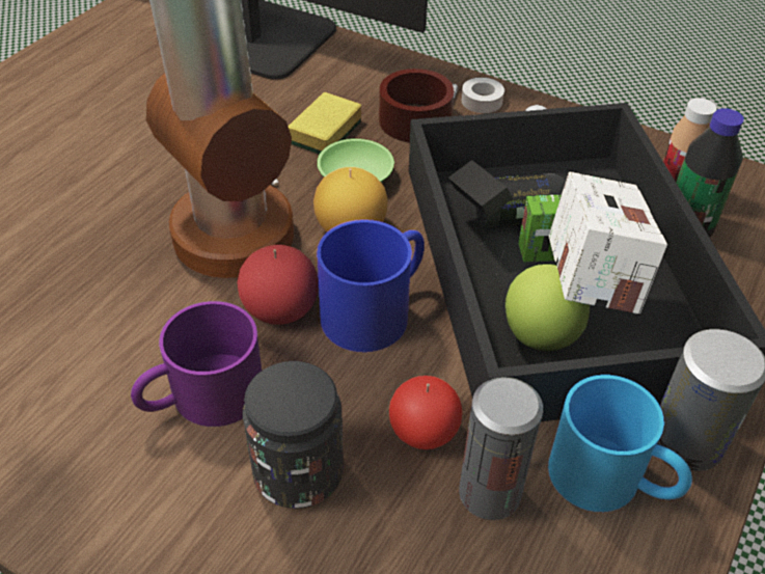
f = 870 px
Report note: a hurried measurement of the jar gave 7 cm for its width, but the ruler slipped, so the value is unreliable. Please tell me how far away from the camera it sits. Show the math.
Physical size ≈ 7.5 cm
Opposite edges: (246, 436), (342, 433)
Size in the image = sqrt((342 - 246)^2 + (436 - 433)^2) = 96 px
Distance = focal length * physical size / size in the image = 870 * 7.5 / 96 = 68.0 cm
